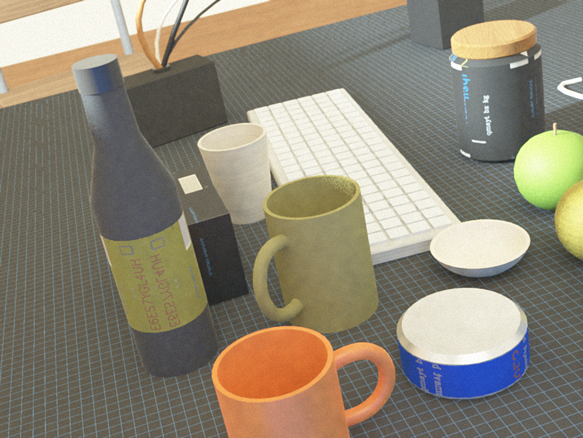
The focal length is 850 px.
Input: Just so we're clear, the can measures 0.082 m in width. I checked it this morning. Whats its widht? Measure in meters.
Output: 0.082 m
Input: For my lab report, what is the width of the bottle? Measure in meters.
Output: ~0.058 m
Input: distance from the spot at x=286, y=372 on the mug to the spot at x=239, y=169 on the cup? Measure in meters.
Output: ~0.306 m
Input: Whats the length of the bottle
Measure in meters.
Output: ~0.236 m
